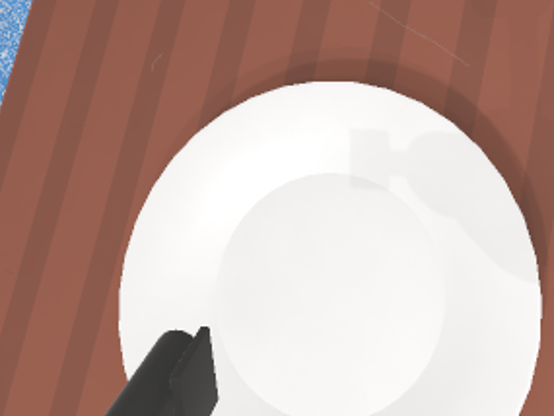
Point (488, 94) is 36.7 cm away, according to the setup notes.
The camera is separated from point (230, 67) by 45.3 cm.
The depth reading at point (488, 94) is 36.7 cm.
